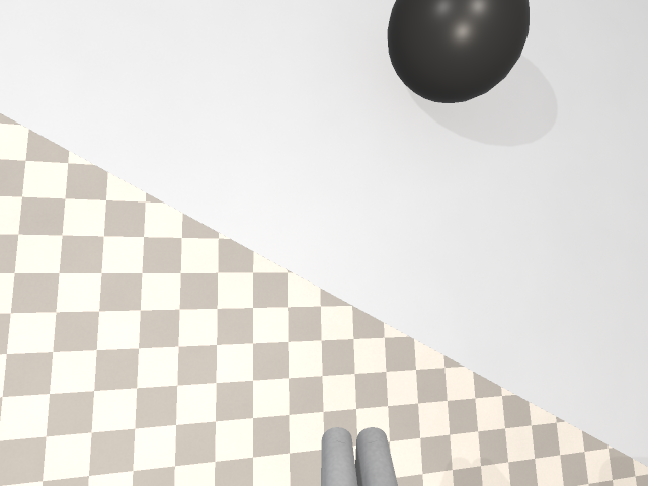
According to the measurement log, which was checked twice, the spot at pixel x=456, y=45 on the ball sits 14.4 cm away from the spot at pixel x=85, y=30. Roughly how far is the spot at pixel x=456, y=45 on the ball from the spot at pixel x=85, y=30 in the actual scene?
14.4 cm
